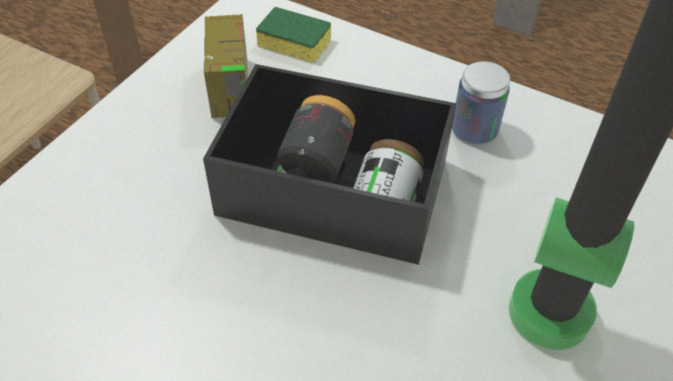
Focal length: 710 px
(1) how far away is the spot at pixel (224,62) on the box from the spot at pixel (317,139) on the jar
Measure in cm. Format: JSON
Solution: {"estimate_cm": 26.6}
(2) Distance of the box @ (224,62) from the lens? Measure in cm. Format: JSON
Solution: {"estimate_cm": 109.3}
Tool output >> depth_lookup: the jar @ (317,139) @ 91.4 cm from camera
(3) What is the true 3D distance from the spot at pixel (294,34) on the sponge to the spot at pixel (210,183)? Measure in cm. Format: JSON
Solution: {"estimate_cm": 38.4}
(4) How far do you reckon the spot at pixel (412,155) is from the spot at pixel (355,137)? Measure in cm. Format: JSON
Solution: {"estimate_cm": 15.7}
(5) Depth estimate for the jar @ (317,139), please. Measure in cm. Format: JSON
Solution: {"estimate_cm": 91.4}
